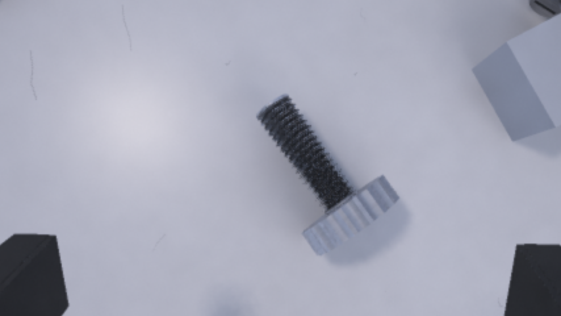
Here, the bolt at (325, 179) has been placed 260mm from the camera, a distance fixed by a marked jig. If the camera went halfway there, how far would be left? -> 130mm.
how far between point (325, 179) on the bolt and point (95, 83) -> 142mm.
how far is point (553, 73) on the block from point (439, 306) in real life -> 136mm.
